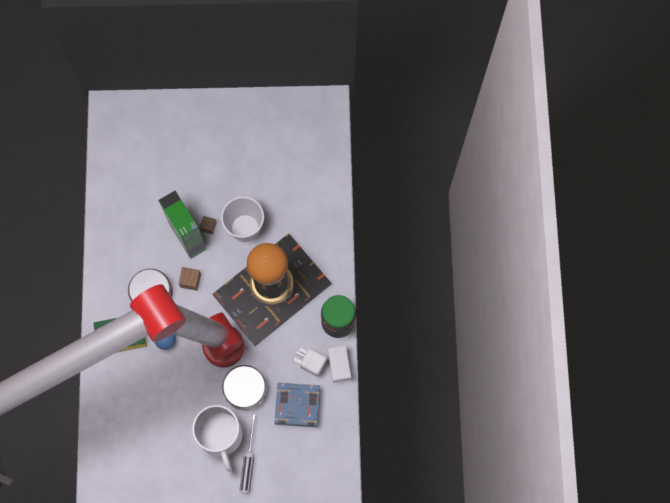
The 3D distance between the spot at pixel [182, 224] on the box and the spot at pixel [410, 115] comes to 125 centimetres.
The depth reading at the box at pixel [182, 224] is 225 centimetres.
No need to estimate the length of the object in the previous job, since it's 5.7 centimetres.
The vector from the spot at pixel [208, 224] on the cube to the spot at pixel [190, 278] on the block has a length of 12 centimetres.
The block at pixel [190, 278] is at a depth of 236 centimetres.
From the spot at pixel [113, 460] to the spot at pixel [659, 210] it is 172 centimetres.
